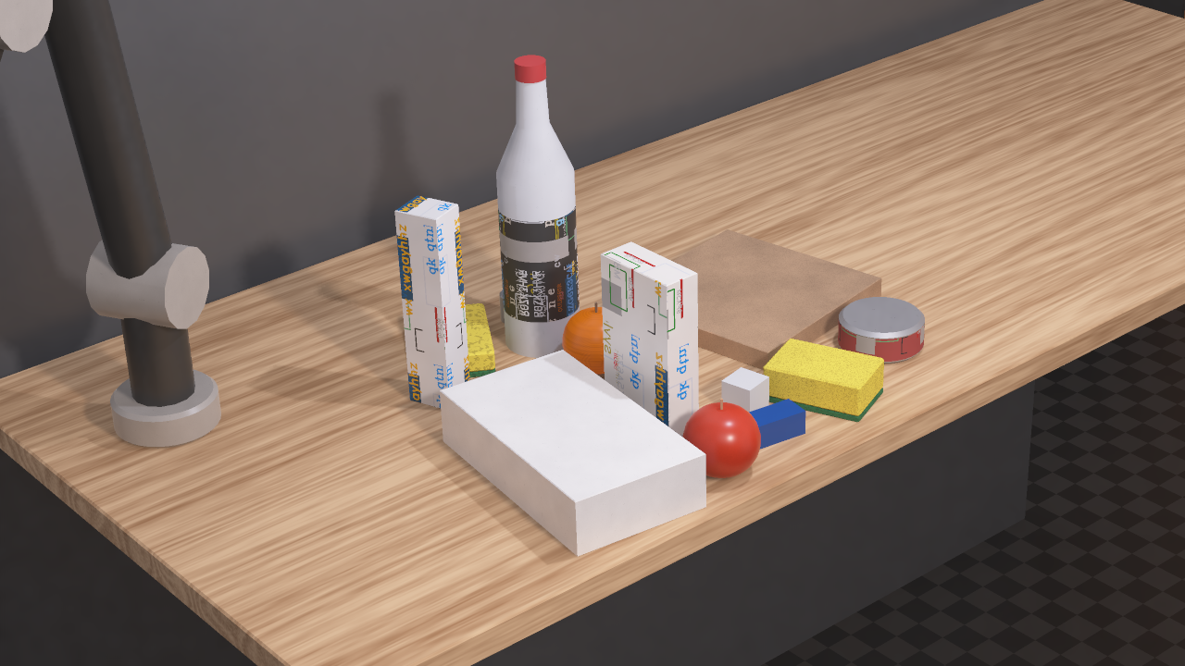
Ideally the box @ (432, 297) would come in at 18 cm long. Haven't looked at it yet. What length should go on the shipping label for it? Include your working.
Depth ≈ 205.5 cm
Edge pixels: (425, 197), (441, 389)
Apparent size = √((441 - 425)² + (389 - 197)²) = 193 px
Focal length ≈ 2190 px
Real size = depth × apparent size / focal length = 205.5 × 193 / 2190 = 18.1 cm
